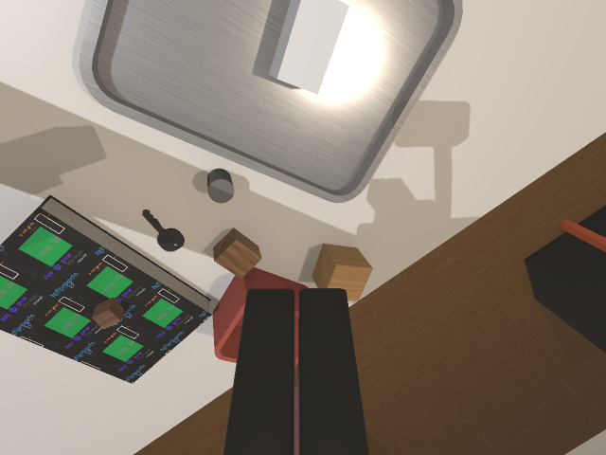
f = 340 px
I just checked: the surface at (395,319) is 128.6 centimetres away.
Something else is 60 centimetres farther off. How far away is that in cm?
188.6 centimetres
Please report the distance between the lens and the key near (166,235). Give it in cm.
24.8 centimetres
